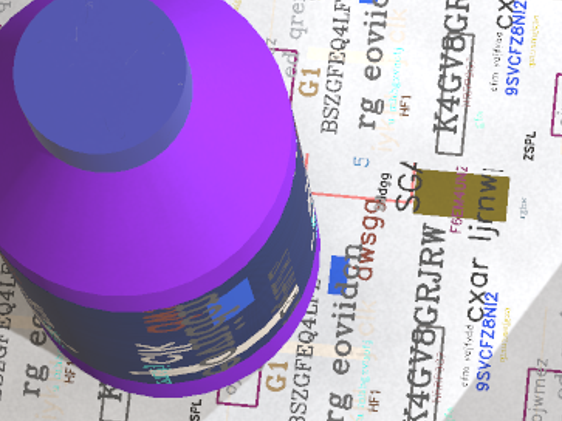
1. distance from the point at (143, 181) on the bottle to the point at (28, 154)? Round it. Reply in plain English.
It's about 2 centimeters.
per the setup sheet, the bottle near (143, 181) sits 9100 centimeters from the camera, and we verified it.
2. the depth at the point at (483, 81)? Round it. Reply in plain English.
The camera is 83 centimeters from the point at (483, 81).
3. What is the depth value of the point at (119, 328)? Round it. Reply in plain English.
The camera is 75 centimeters from the point at (119, 328).
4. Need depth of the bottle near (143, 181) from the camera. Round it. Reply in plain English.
Roughly 71 centimeters. The 9100 centimeters figure must have the wrong number or unit.
